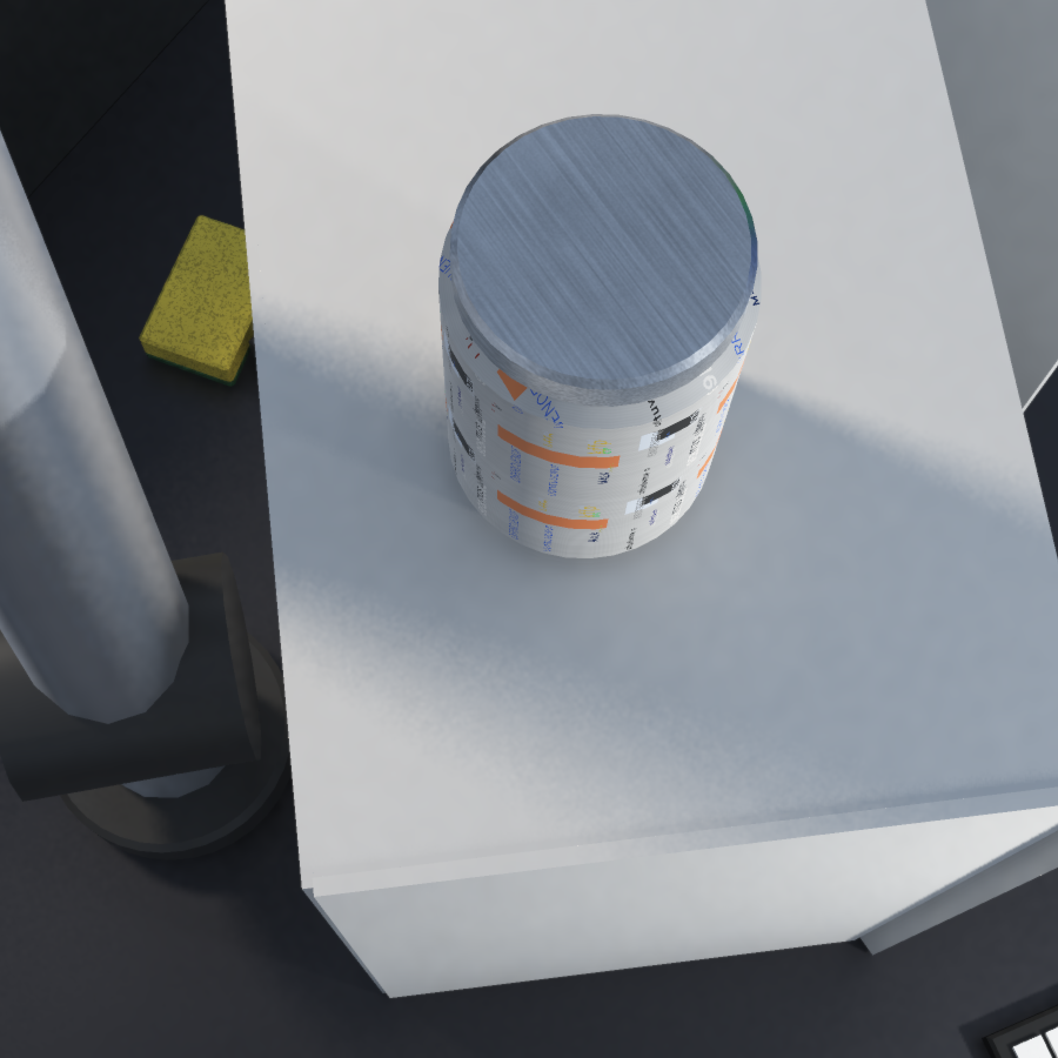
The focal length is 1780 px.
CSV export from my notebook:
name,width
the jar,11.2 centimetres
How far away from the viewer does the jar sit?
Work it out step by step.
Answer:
Actual size = 11.2 cm (given)
Opposite edges: (442, 336), (751, 336)
Apparent size = 751 - 442 = 309 px
Depth = focal length * actual size / apparent size = 1780 * 11.2 / 309 = 64.5 cm
